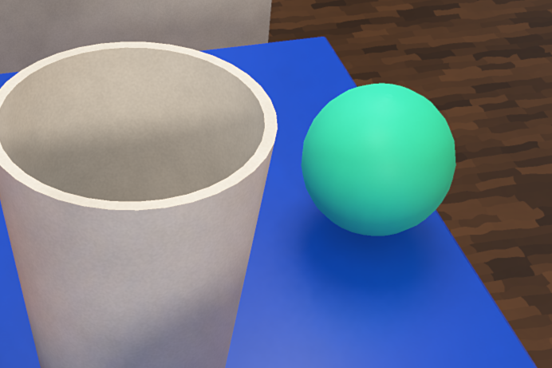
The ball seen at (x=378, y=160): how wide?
roughly 52 mm
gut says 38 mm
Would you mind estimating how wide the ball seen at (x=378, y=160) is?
Around 52 mm, I'd say.
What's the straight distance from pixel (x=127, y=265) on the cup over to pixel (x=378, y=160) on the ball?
approx 144 mm
